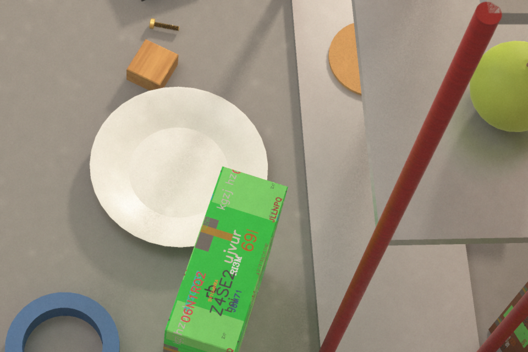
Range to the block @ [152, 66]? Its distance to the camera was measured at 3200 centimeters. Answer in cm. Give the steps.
3200 centimeters can't be right, so I'll go by the picture.
True size ≈ 4.3 cm
Edges: (133, 58), (170, 75)
Size in pixels = √((170 - 133)² + (75 - 58)²) = 41 px
Focal length ≈ 1260 px
Distance from the camera = focal length × true size / size in pixels = 1260 × 4.3 / 41 = 132.1 cm
